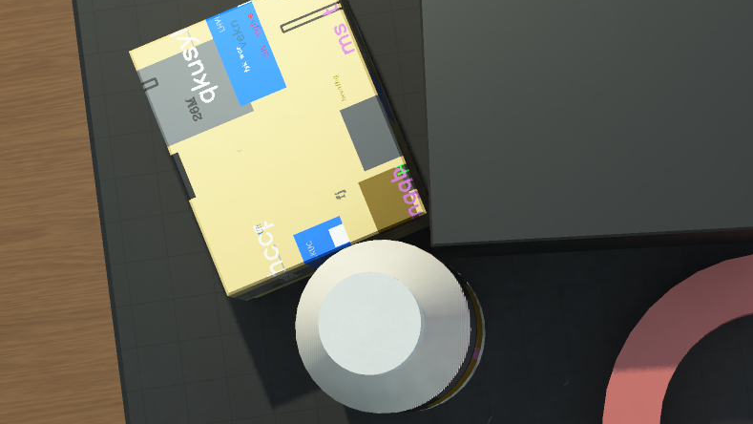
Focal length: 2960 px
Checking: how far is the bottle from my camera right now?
The camera is 862 mm from the bottle.

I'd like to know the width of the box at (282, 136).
70 mm or so.

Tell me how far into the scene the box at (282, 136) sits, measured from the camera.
937 mm, roughly.

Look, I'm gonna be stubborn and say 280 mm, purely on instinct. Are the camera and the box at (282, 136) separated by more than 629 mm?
yes

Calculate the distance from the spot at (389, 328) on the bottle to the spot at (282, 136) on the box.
approx 102 mm

